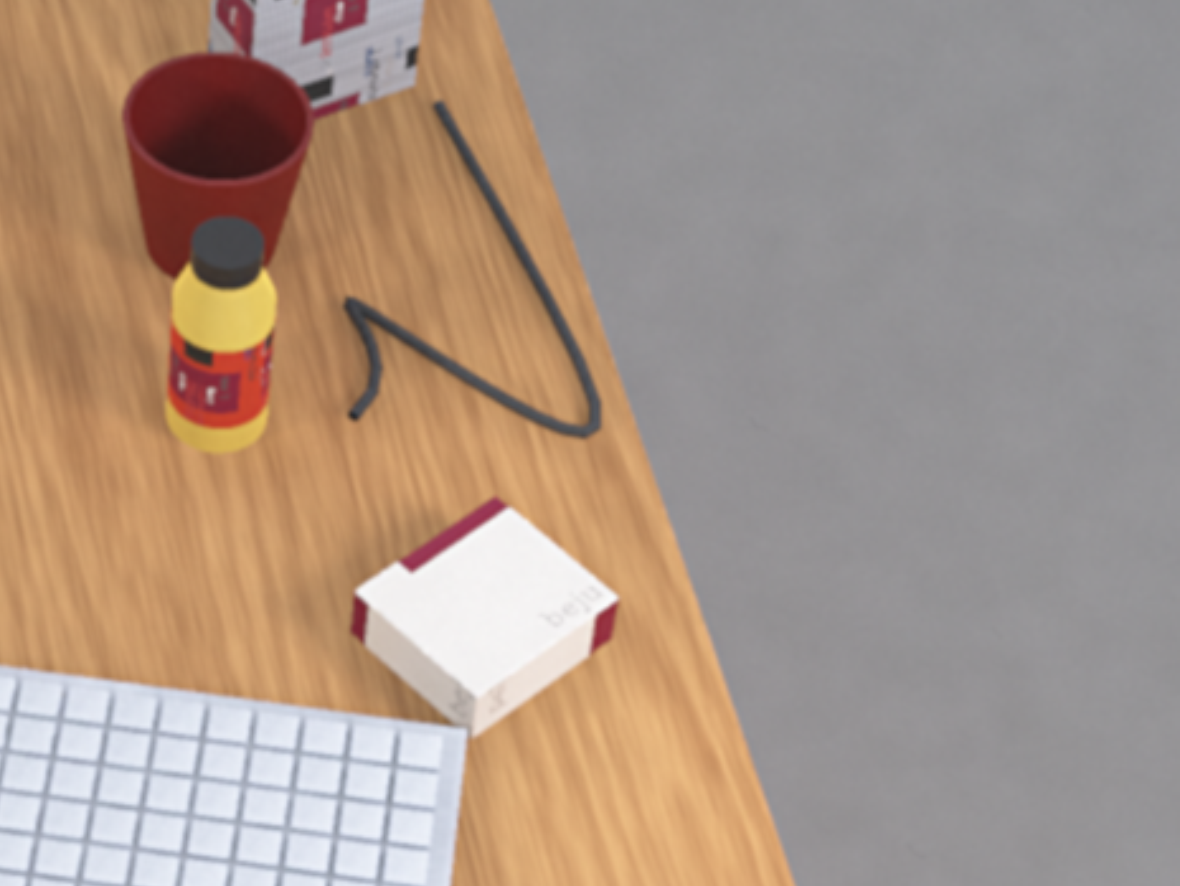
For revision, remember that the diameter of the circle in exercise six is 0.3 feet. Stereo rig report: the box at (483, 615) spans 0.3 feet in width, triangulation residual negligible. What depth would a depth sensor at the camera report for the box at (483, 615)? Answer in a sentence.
The distance from the camera to the box at (483, 615) is 6.6 feet.

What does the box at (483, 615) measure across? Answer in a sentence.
The width across the box at (483, 615) works out to 0.3 feet.

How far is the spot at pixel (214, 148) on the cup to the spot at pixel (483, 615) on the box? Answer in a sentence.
The 3D distance between the spot at pixel (214, 148) on the cup and the spot at pixel (483, 615) on the box comes to 1 foot.

